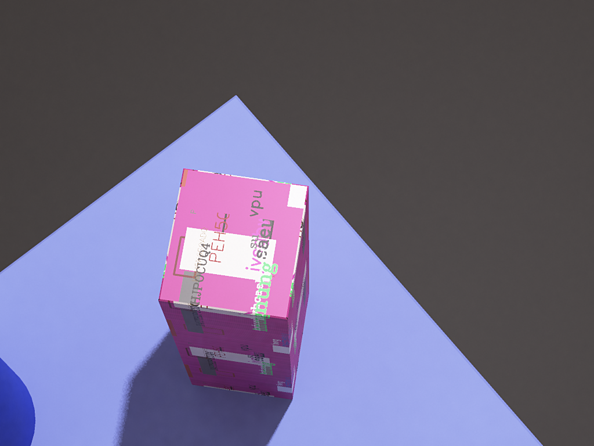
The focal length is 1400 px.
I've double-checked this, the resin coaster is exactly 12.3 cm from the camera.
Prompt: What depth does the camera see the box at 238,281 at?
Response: approx. 72.6 cm

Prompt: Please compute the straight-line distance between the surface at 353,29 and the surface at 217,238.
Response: approx. 110.2 cm

